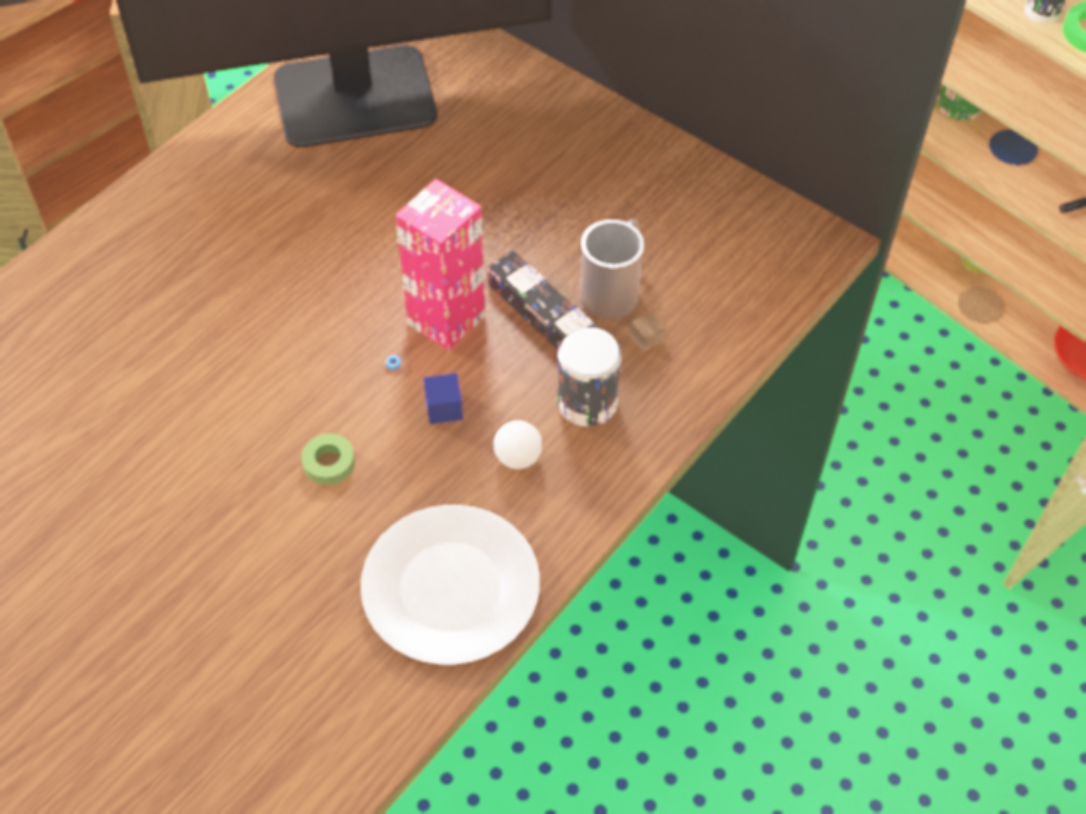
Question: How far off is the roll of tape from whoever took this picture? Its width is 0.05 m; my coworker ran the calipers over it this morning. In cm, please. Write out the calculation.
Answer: Actual size ≈ 5.0 cm (given)
Edge pixels: (302, 459), (353, 459)
Size in the image = 353 - 302 = 51 px
Focal length ≈ 1480 px
Distance from the camera = focal length × actual size / size in the image = 1480 × 5.0 / 51 = 145.1 cm
